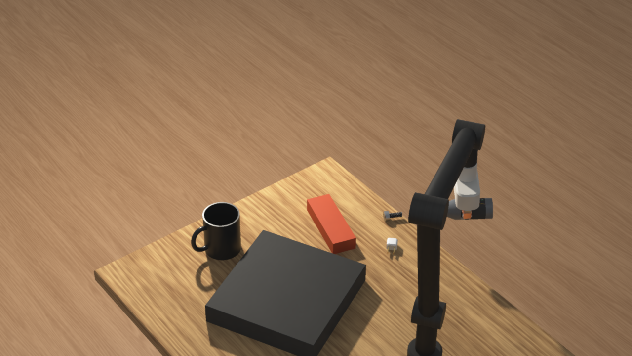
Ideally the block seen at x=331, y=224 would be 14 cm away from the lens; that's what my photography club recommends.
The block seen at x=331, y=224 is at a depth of 264 cm.
